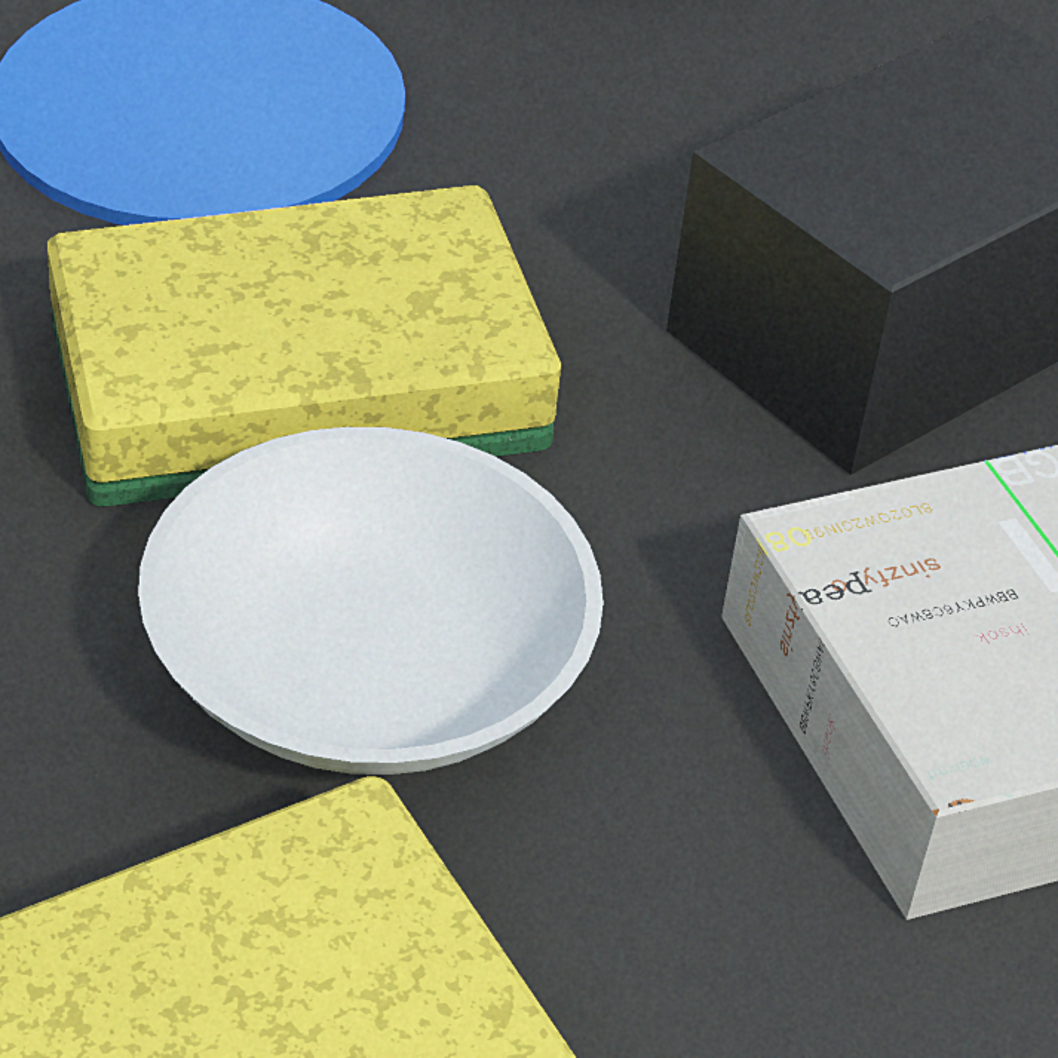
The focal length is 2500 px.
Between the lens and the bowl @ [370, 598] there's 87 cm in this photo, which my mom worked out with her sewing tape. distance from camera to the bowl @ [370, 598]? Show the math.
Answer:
Depth = 87.0 cm (as stated)
No estimate is needed, so the answer is 87.0 cm.
